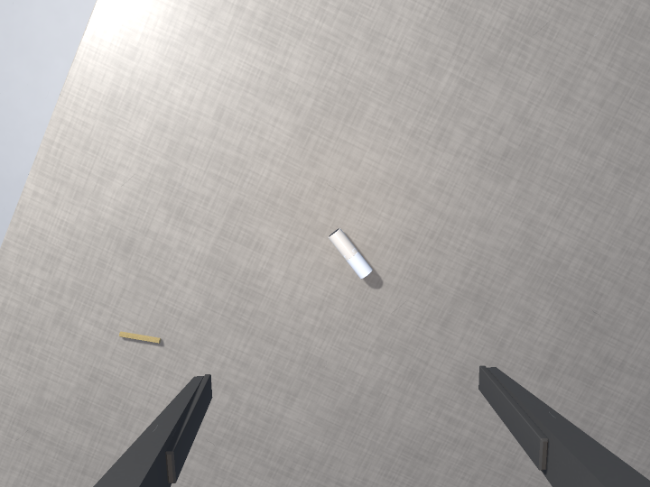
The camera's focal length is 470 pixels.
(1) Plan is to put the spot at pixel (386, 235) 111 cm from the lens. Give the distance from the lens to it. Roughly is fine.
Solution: It's roughly 45 cm from the lens.
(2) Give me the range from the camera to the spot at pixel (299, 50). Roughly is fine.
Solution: Estimated at 42 cm.
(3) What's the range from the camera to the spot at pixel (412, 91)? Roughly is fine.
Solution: Roughly 43 cm from the viewpoint.
